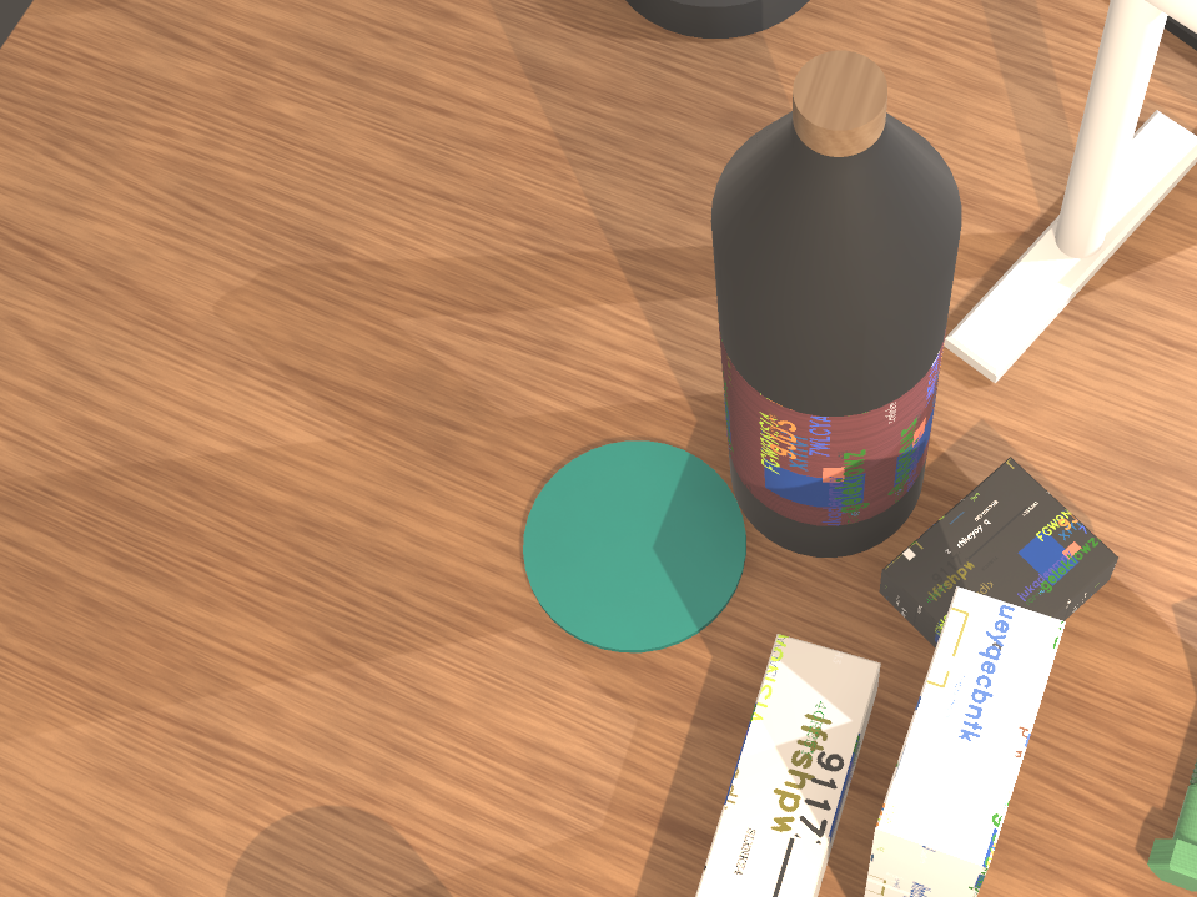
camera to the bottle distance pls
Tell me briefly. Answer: 69.8 centimeters, roughly.
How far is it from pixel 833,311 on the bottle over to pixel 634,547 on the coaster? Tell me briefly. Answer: Straight line: 24.9 centimeters.
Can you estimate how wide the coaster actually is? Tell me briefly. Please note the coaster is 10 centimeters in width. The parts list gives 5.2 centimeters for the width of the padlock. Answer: 10 centimeters, as you mentioned.
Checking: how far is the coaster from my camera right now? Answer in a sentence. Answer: It's 91.5 centimeters away.
